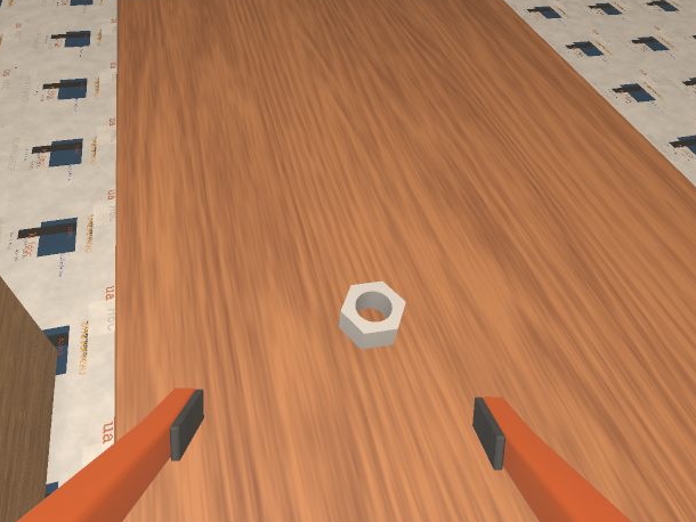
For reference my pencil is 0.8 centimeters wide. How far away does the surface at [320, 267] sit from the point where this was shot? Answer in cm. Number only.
36.9
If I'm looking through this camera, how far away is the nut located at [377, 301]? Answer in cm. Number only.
34.1
